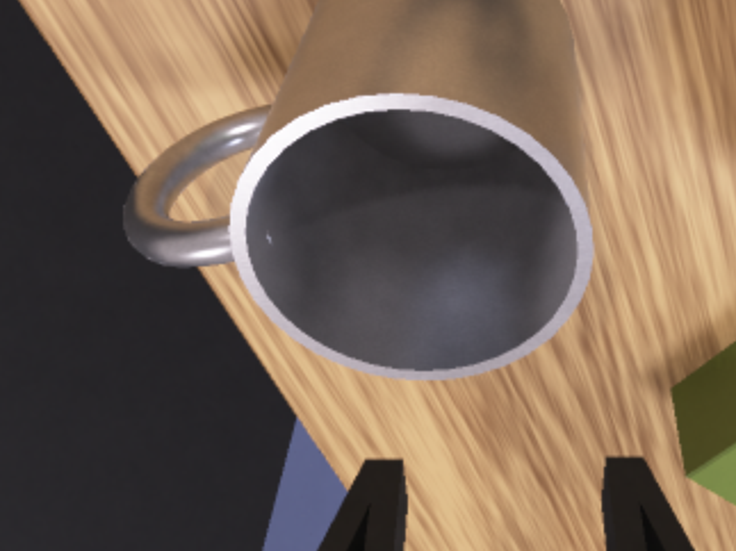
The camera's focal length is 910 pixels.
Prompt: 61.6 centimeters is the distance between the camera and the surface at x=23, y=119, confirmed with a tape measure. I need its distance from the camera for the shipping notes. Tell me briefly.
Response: It's 61.6 centimeters away.

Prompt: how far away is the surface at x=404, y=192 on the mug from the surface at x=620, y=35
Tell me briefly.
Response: I get 6.1 centimeters.

